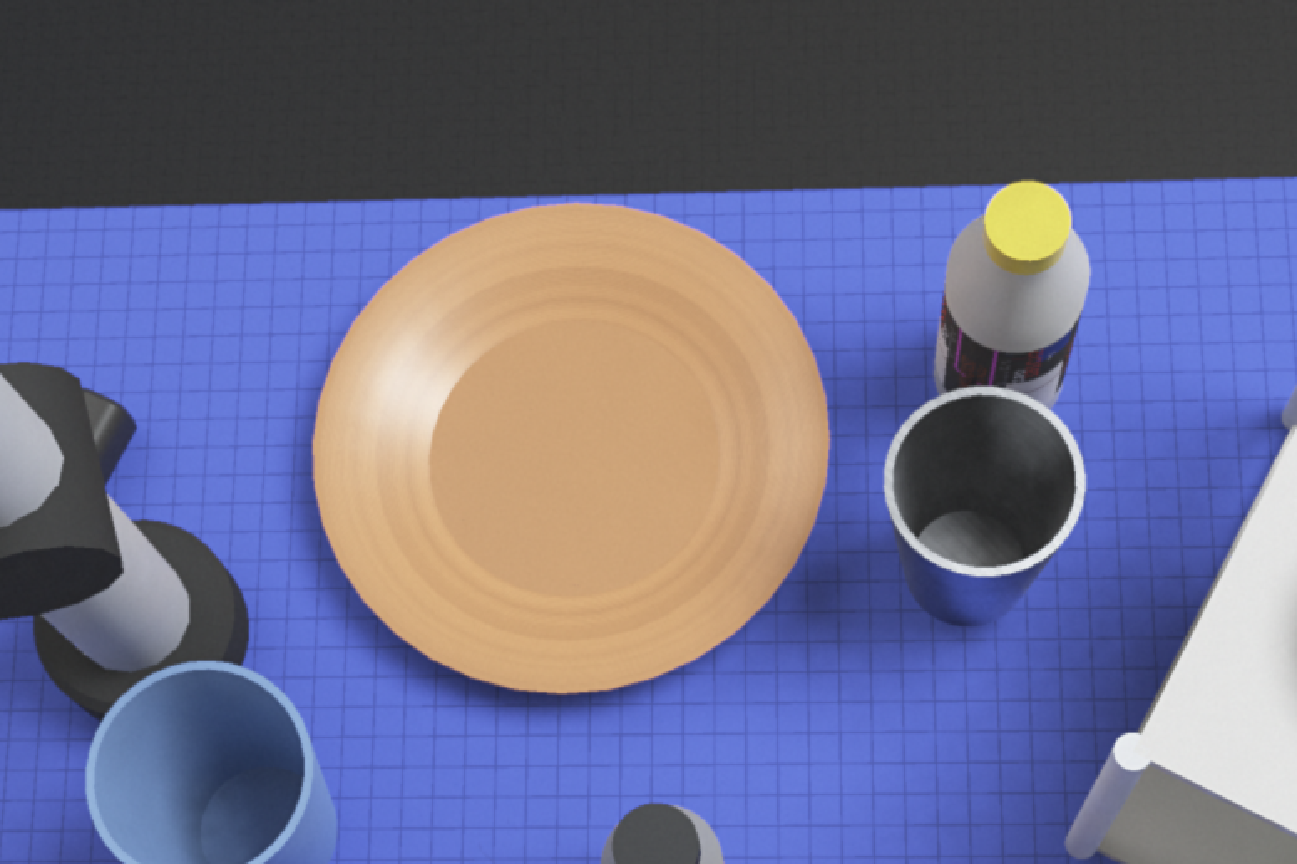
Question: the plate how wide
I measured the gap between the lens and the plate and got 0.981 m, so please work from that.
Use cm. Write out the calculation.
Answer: Distance from the camera ≈ 98.1 cm, as given
Edge pixels: (391, 627), (749, 268)
Size in the image = √((749 - 391)² + (627 - 268)²) = 507 px
Focal length ≈ 2450 px
Real size = distance from the camera · size in the image / focal length = 98.1 · 507 / 2450 = 20.3 cm
